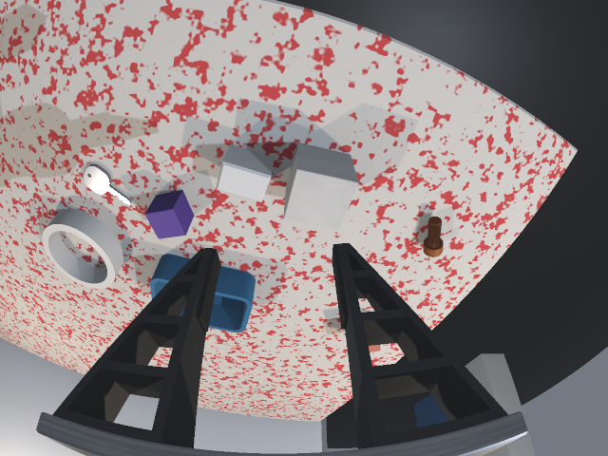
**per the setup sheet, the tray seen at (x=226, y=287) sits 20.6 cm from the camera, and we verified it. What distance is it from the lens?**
20.6 cm

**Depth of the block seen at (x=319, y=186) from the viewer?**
14.2 cm

